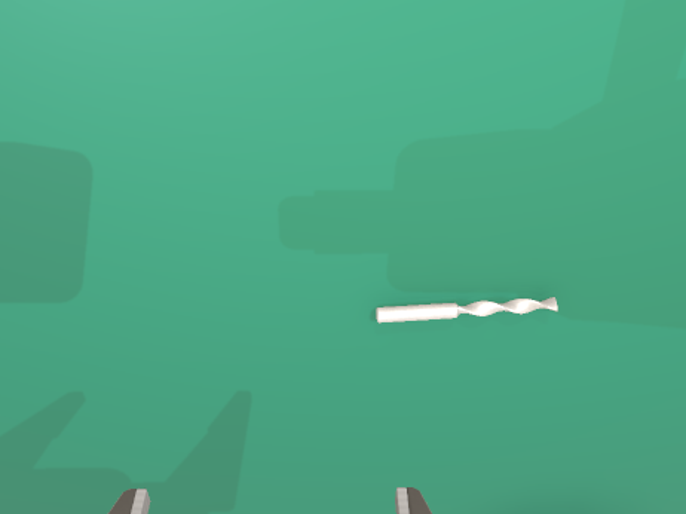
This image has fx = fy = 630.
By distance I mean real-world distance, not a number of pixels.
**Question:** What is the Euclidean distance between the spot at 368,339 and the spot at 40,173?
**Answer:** Close to 12.3 centimeters.

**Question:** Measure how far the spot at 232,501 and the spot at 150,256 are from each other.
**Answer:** Roughly 15.1 centimeters.

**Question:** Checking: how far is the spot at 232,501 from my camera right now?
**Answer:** I'd estimate 29.9 centimeters.

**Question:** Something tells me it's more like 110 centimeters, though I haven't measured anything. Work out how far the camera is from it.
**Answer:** It's about 29.9 centimeters away.

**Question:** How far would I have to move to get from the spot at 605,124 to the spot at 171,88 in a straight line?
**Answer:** approx 12.1 centimeters

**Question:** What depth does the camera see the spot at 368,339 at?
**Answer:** Approximately 23.2 centimeters.

